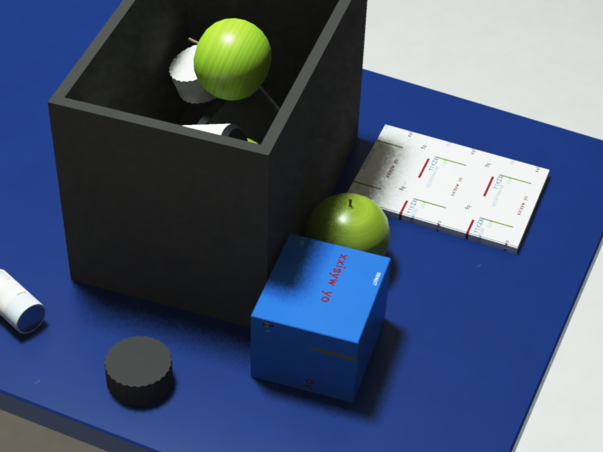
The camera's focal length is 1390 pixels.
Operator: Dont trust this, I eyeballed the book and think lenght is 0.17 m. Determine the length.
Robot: 0.18 m
